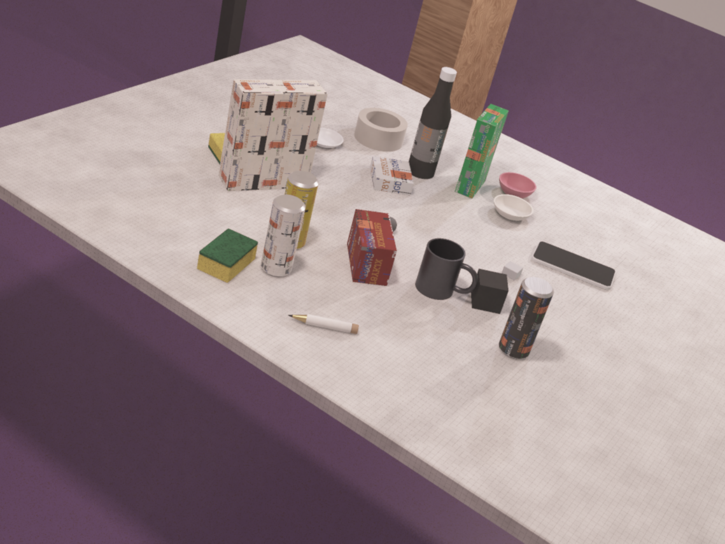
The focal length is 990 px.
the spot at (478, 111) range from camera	3.33 m
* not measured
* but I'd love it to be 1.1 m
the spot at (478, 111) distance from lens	3.33 m
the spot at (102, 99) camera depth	2.04 m
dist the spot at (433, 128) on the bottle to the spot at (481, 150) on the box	0.11 m
